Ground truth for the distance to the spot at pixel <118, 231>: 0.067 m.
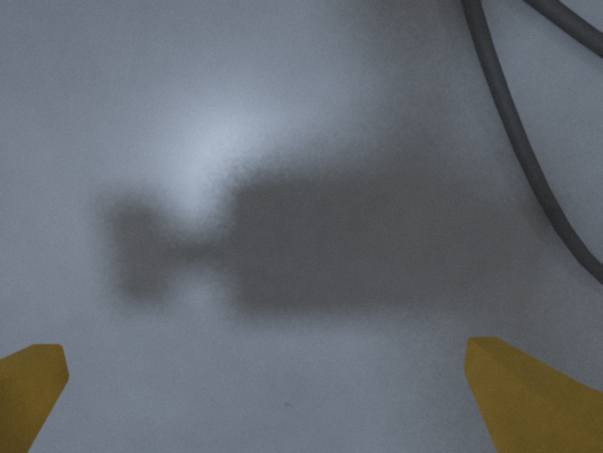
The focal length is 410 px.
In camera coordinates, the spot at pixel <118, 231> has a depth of 0.067 m.
